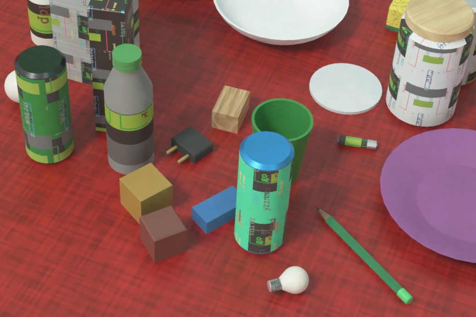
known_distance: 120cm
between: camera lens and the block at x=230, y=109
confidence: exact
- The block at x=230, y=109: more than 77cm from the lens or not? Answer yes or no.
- Yes
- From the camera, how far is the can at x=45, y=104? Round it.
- 109cm
